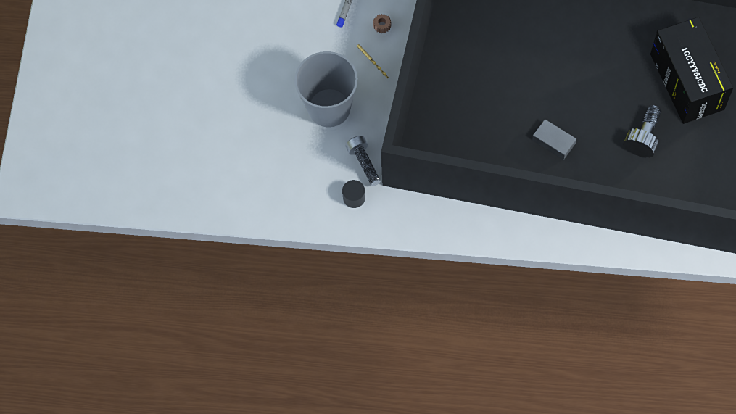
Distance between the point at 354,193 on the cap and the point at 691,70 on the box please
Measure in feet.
1.7 feet.
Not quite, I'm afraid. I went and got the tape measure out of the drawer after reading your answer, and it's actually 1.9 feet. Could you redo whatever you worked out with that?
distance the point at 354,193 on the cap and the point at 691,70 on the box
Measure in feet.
1.9 feet.
